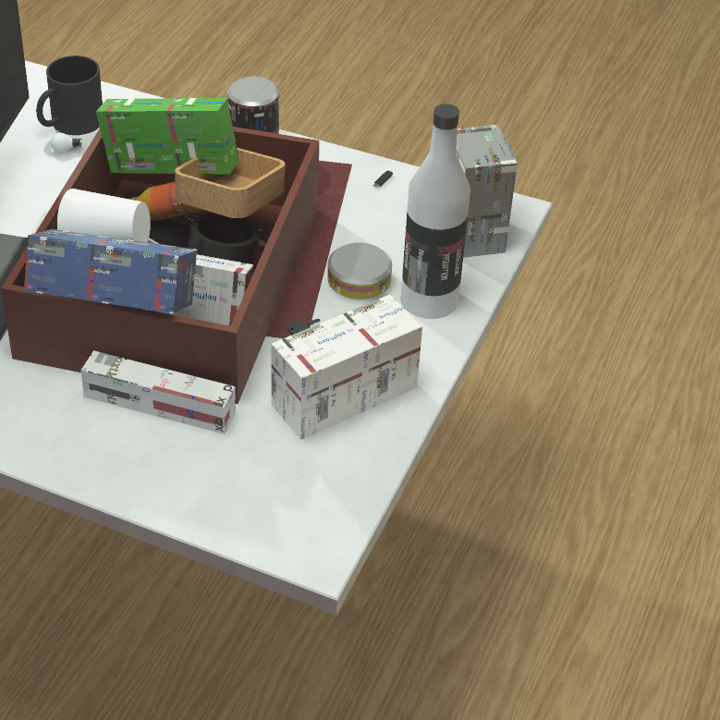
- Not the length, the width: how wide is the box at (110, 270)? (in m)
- 0.08 meters
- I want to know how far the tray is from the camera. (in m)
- 1.97 meters
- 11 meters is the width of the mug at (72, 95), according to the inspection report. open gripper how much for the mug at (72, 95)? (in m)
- About 0.09 meters, going by the photo. Is 11 meters a typo?
